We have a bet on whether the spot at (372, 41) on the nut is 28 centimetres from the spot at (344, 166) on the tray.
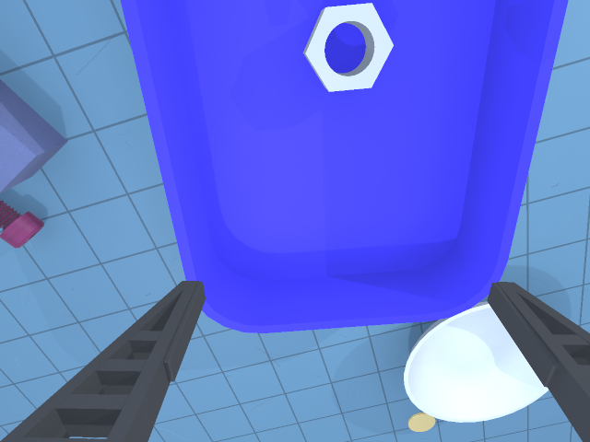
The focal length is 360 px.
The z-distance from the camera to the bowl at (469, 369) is 26 centimetres.
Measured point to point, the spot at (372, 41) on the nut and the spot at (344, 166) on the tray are 6 centimetres apart.
